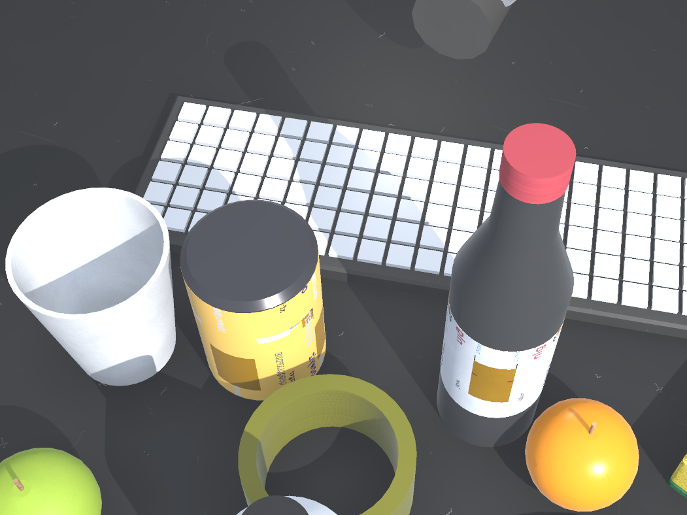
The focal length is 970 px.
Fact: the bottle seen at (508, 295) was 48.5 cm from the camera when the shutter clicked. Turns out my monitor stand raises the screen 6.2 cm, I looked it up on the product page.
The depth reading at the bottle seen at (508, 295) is 48.5 cm.
